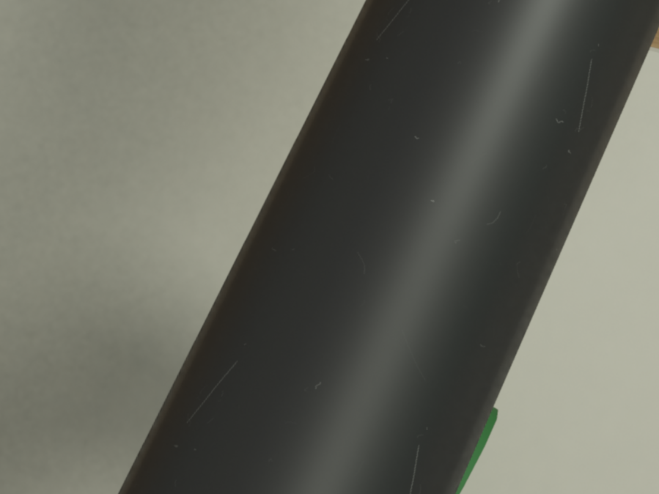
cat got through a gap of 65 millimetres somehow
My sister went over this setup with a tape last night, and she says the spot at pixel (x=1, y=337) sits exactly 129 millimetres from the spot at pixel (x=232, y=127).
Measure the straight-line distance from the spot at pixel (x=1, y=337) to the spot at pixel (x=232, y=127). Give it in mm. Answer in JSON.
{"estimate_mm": 129}
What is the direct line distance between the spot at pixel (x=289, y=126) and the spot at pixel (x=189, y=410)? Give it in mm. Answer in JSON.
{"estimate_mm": 496}
